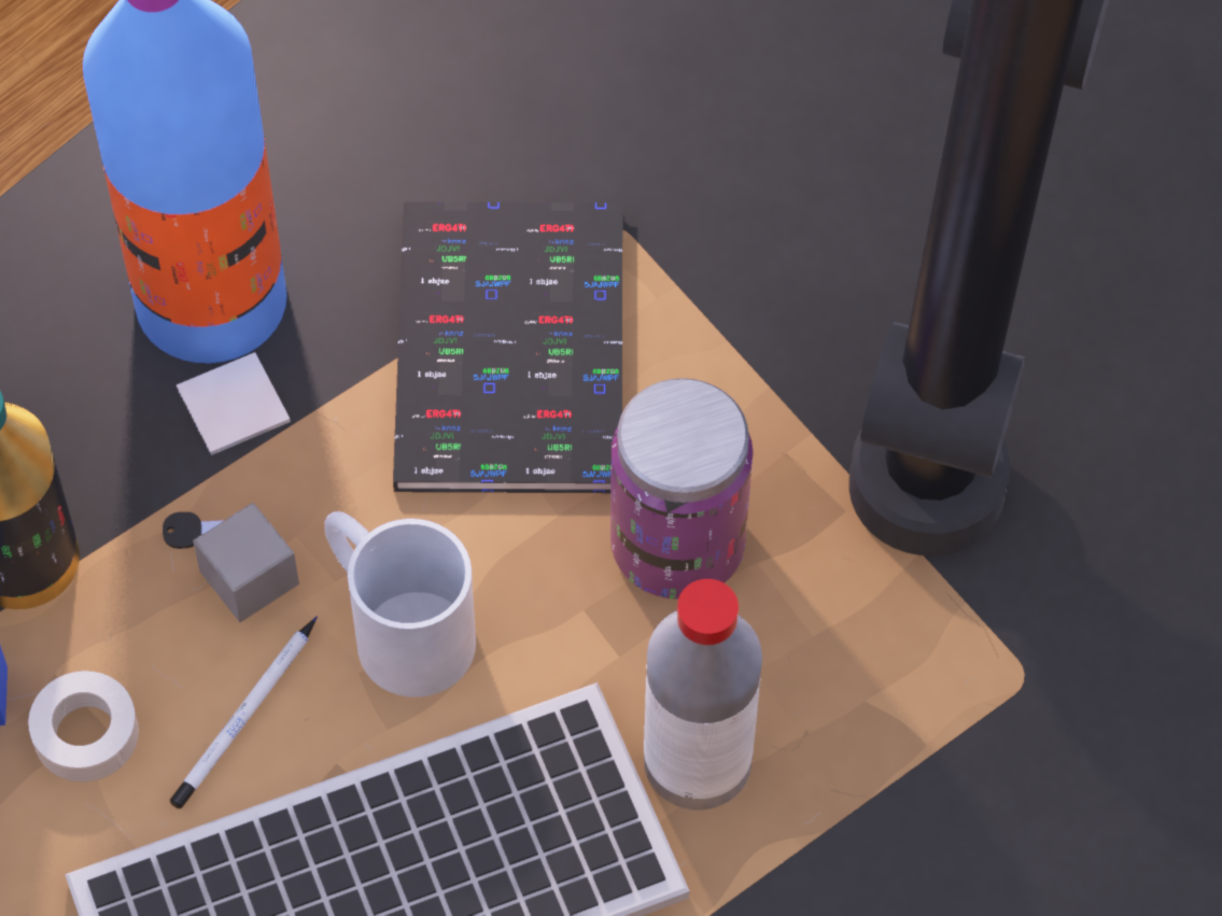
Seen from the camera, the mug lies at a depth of 1.86m.
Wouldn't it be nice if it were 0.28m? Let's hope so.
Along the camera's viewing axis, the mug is 1.86m out.
